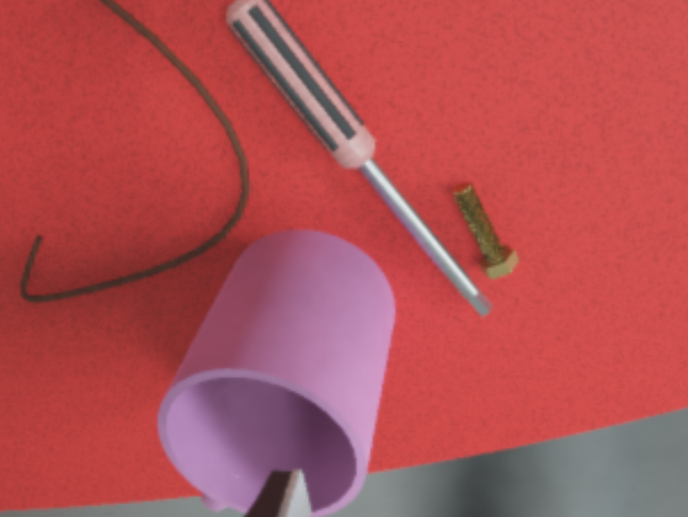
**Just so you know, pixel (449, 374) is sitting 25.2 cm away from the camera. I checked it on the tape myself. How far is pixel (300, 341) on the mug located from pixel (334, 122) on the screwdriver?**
approx. 6 cm

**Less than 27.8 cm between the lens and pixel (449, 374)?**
yes

